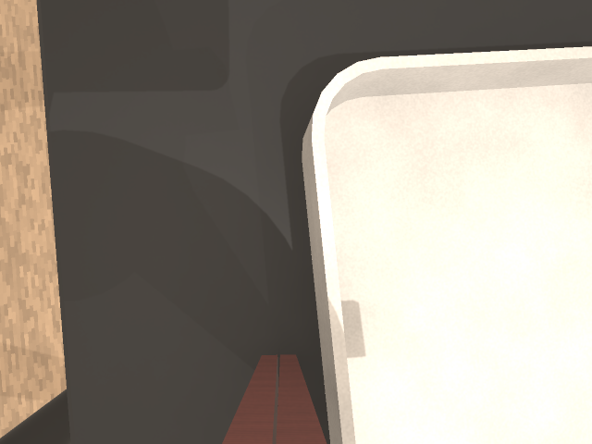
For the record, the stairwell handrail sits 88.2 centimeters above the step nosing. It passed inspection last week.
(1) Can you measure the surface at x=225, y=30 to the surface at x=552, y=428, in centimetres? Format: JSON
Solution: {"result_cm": 14.1}
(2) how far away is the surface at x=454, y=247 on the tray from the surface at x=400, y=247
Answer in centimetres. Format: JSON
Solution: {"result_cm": 1.5}
